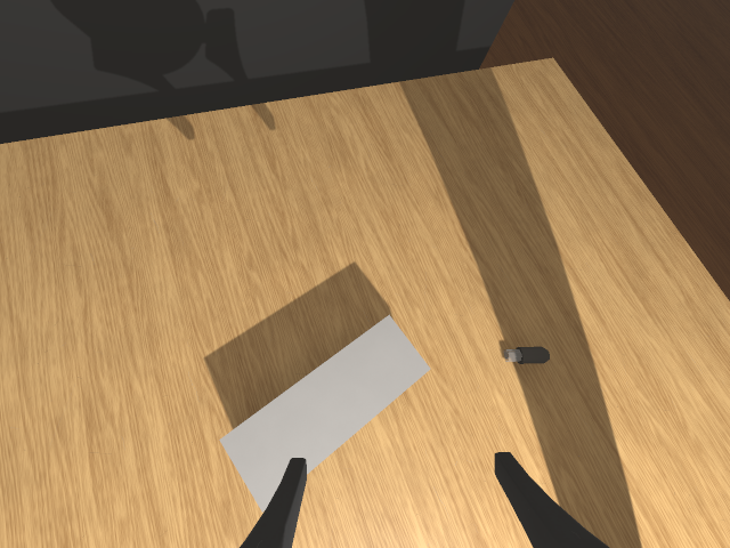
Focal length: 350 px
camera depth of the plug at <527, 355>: 36cm
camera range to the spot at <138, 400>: 30cm
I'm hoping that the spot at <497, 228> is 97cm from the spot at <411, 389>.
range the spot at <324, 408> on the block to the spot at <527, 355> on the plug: 22cm
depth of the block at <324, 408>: 27cm
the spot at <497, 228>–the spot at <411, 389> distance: 22cm
